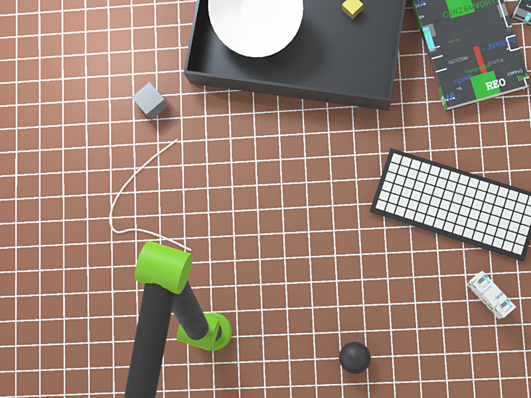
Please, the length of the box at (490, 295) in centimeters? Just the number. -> 9
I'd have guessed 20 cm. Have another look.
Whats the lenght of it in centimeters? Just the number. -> 9
